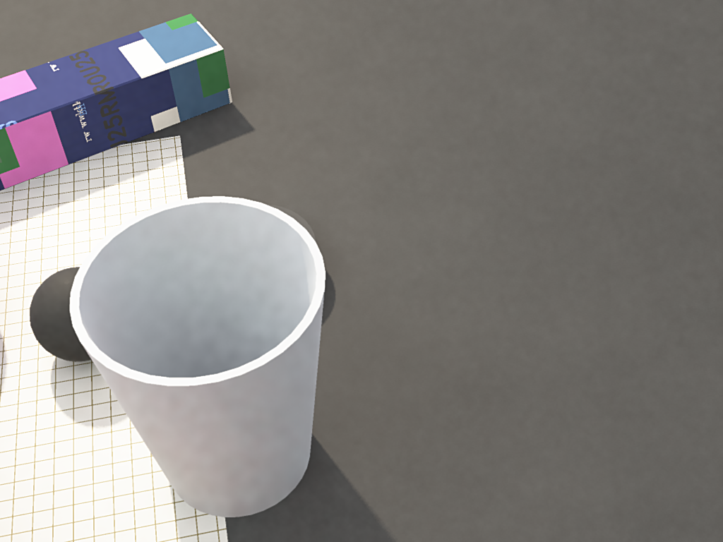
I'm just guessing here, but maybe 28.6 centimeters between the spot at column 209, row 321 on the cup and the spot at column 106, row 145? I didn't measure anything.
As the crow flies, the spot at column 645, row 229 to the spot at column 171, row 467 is 26.9 centimeters.
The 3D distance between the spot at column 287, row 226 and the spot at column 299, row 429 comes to 7.7 centimeters.
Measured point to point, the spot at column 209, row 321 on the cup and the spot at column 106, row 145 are 19.4 centimeters apart.
